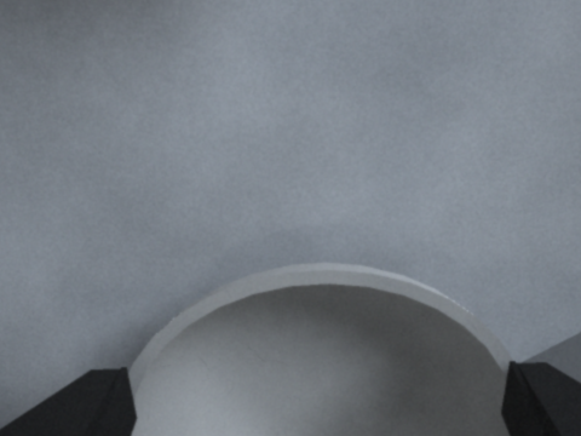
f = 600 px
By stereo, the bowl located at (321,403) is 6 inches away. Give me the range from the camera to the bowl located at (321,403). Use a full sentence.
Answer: The range from the camera to the bowl located at (321,403) is 6 inches.
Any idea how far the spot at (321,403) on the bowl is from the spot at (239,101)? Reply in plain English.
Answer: Straight-line distance, the spot at (321,403) on the bowl to the spot at (239,101): 3.2 inches.
